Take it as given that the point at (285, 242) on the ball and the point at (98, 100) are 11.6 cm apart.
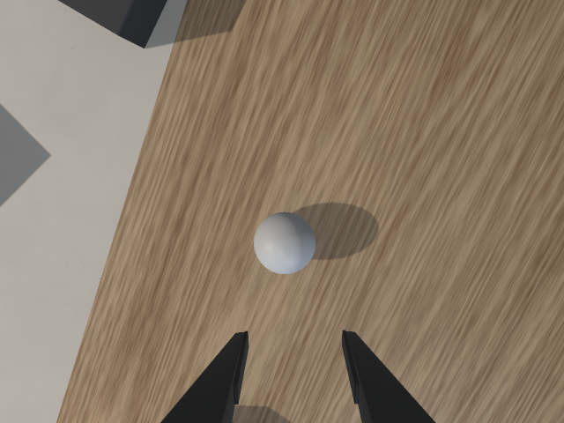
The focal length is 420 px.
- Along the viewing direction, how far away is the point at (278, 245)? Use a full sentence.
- The range from the camera to the point at (278, 245) is 18.8 cm.
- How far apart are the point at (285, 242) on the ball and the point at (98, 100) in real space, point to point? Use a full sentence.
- In the real scene, the point at (285, 242) on the ball and the point at (98, 100) are separated by 11.6 cm, point to point.
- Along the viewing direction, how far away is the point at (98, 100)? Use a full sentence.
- The camera is separated from the point at (98, 100) by 20.5 cm.
